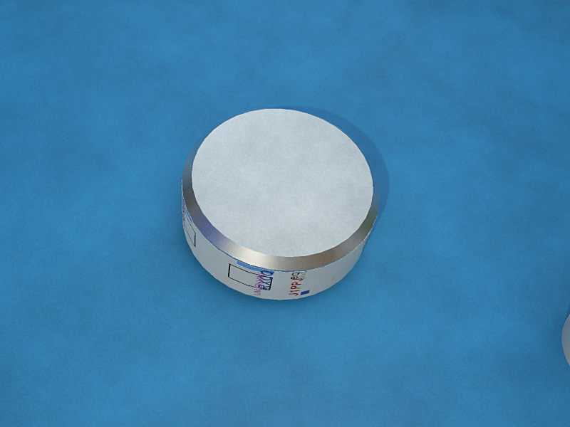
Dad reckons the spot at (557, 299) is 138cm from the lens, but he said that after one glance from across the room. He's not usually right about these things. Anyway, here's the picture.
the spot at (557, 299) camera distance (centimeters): 30
